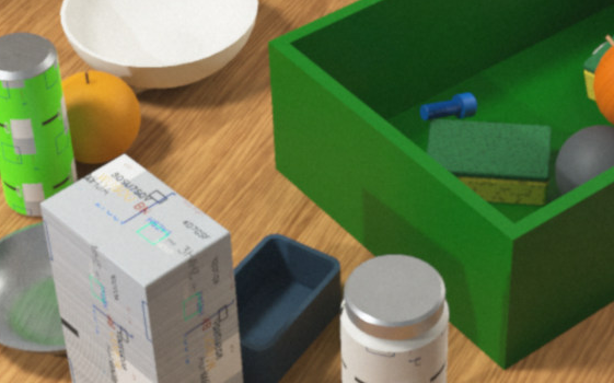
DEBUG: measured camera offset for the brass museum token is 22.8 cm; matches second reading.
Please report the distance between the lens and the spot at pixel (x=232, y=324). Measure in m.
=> About 1.014 m.
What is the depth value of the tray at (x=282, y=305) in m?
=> About 1.16 m.
